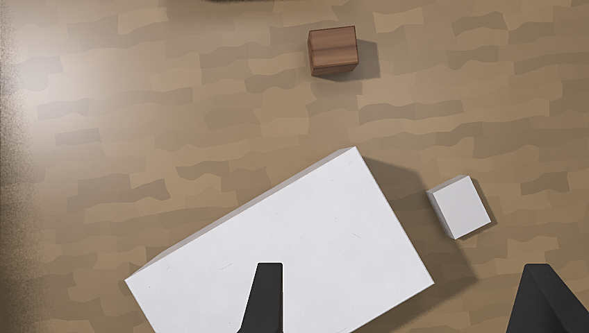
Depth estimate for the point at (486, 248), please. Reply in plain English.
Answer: 40.8 centimetres from the camera.
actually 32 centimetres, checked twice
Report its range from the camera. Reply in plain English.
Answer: That's 32 centimetres.
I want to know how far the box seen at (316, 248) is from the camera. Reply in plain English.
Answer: 24.2 centimetres.
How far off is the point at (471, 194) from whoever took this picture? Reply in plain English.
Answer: 30.3 centimetres.
